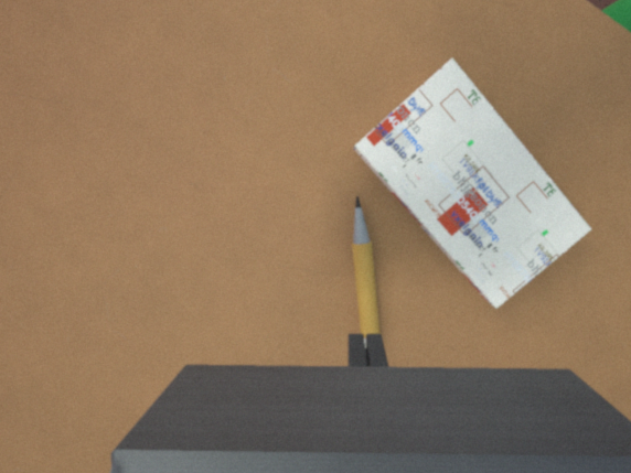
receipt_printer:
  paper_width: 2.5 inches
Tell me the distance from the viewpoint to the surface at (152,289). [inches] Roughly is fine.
~12 inches.

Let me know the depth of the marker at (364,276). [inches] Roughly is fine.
~11 inches.

